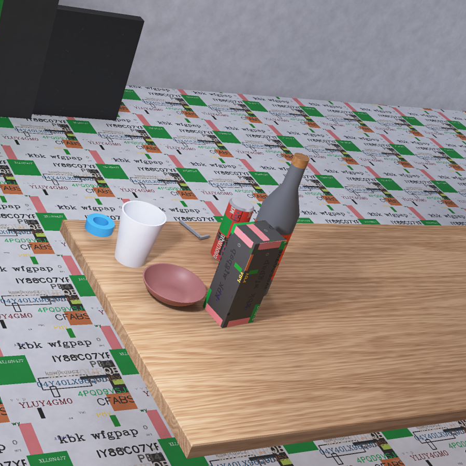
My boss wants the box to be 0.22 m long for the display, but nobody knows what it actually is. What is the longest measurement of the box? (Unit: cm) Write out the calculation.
Depth ≈ 170.8 cm
Edges: (221, 326), (265, 220)
Size in the image = √((265 − 221)² + (326 − 220)²) = 115 px
Focal length ≈ 930 px
True size = depth × size in the image ÷ focal length = 170.8 × 115 ÷ 930 = 21.1 cm
